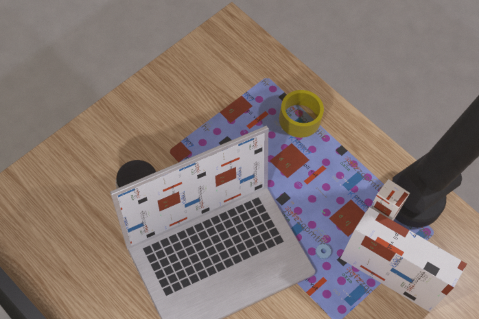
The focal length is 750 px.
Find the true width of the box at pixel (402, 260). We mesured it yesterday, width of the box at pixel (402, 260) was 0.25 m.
0.25 m

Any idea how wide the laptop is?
~0.39 m

